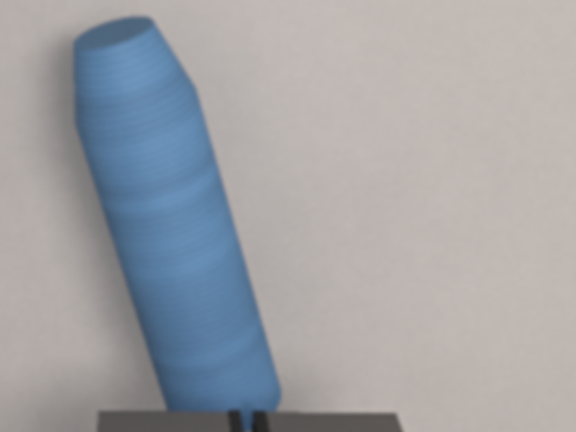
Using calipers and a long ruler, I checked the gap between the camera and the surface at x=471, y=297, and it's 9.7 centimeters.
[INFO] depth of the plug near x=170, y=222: 8.2 centimeters.
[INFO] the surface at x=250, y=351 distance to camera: 8.8 centimeters.
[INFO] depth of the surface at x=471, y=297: 9.7 centimeters.
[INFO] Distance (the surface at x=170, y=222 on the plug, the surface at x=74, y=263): 1.3 centimeters.
